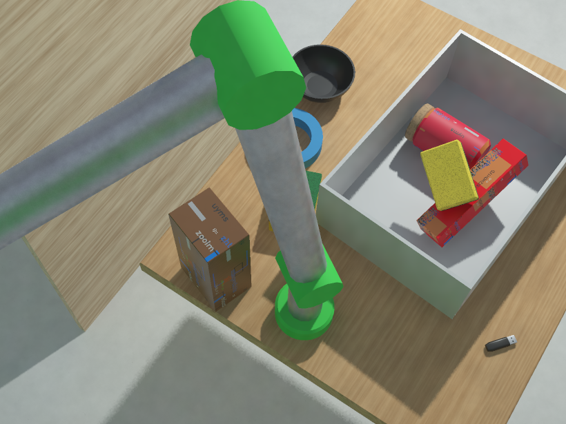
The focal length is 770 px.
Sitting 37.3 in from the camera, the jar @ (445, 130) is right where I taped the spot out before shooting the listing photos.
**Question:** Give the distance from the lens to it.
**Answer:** You said it's 37.3 in.

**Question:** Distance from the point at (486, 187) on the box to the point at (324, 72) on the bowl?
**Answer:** 11.2 in

